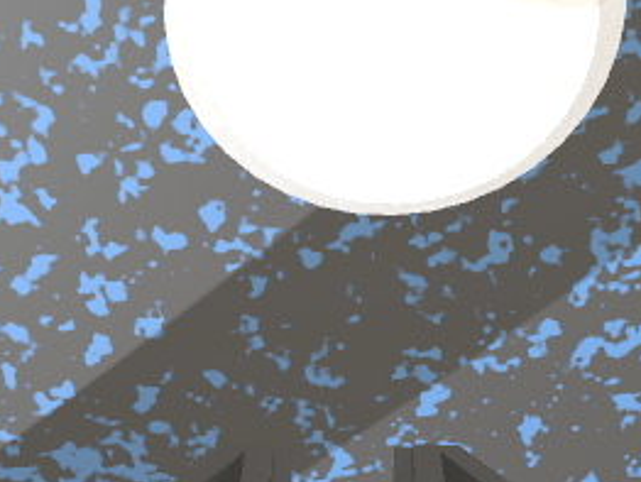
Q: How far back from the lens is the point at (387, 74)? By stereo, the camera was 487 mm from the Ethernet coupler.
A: 160 mm.
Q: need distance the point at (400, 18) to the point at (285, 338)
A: 196 mm.
